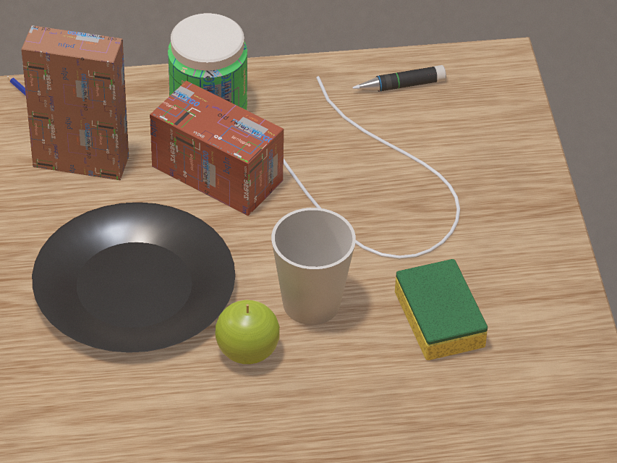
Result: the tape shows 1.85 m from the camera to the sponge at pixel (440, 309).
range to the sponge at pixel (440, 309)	1.85 m
